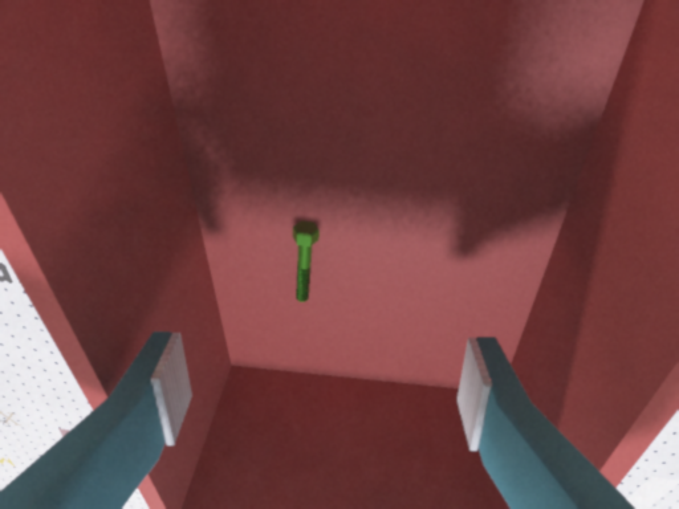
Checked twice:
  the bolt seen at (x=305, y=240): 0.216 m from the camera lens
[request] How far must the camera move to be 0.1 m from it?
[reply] 0.116 m
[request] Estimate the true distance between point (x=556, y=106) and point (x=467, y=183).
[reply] 0.042 m
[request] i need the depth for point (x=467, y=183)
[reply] 0.2 m
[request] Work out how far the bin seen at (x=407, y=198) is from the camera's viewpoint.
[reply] 0.208 m
